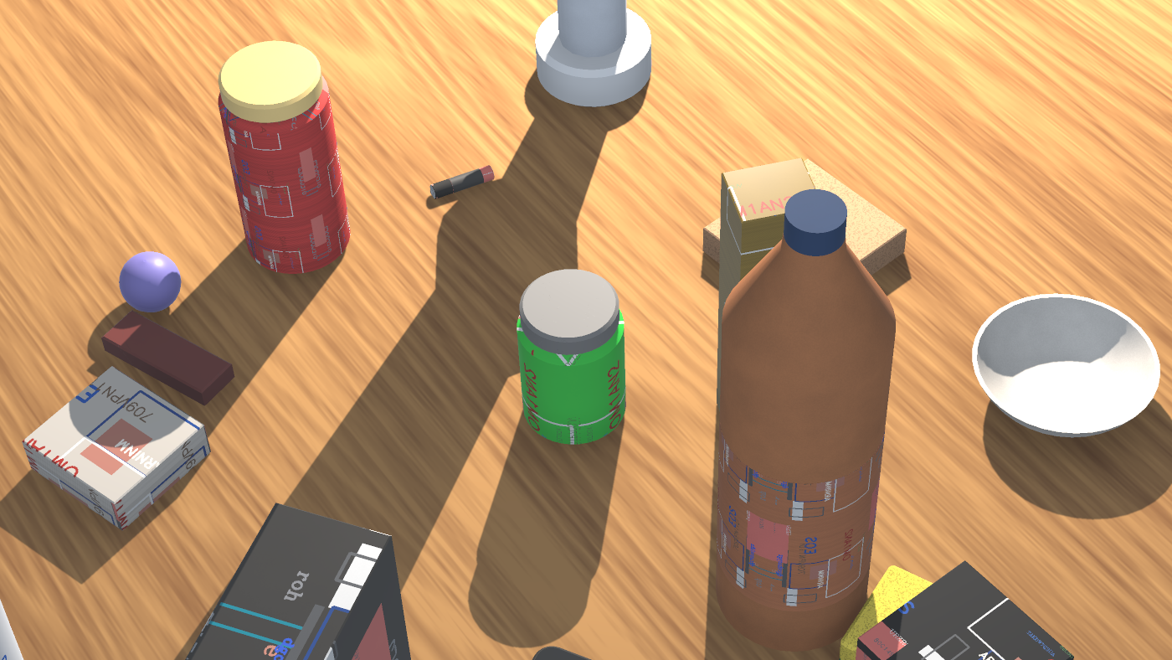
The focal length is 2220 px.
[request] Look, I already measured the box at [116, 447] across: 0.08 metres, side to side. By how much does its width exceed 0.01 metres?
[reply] 0.07 metres.
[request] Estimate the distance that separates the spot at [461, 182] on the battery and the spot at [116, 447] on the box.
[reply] 0.31 metres.
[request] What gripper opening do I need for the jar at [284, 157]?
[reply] 0.07 metres.
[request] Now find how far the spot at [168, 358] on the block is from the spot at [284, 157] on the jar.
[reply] 0.15 metres.
